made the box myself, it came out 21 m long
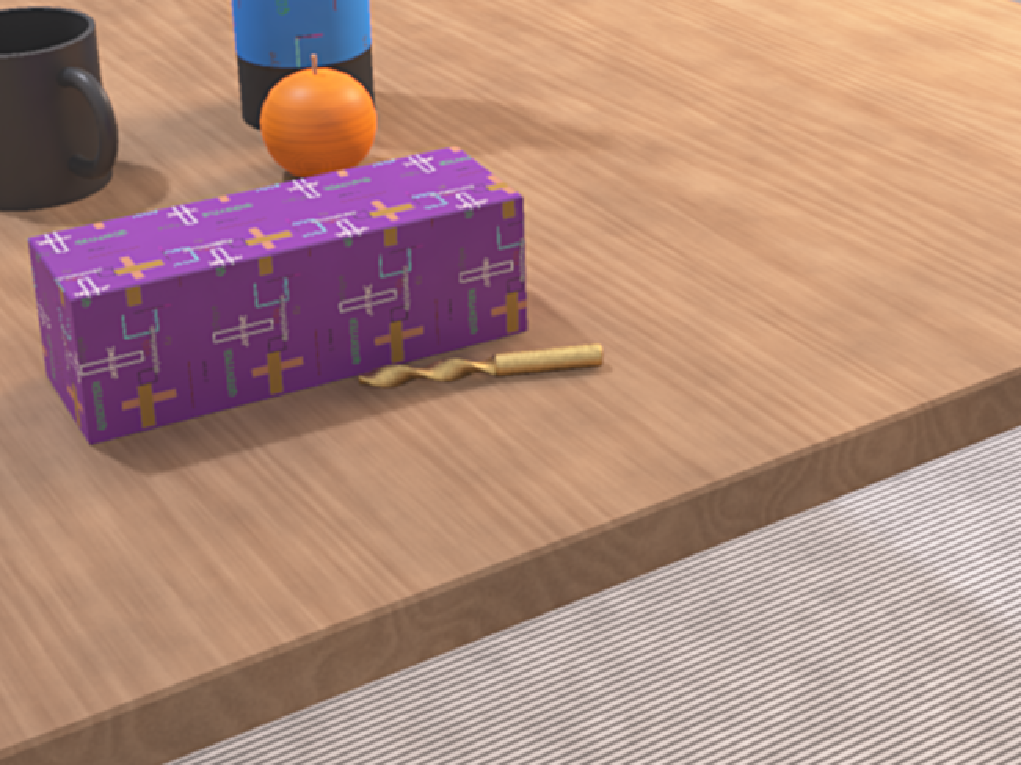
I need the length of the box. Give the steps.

21 m can't be right, so I'll go by the picture.
Depth ≈ 83.9 cm
Opposite edges: (43, 344), (524, 241)
Apparent size = √((524 − 43)² + (344 − 241)²) = 492 px
Focal length ≈ 2000 px
True size = depth × apparent size ÷ focal length = 83.9 × 492 ÷ 2000 = 20.6 cm
